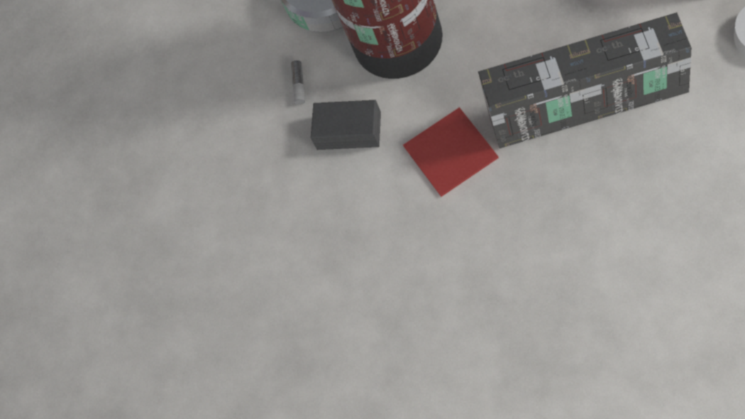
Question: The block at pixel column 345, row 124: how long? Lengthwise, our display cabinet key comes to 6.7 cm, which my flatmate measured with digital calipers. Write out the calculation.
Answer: Depth ≈ 113.7 cm
Edges: (311, 126), (380, 123)
Apparent size = √((380 - 311)² + (126 - 123)²) = 69 px
Focal length ≈ 1250 px
Physical size = depth × apparent size / focal length = 113.7 × 69 / 1250 = 6.3 cm
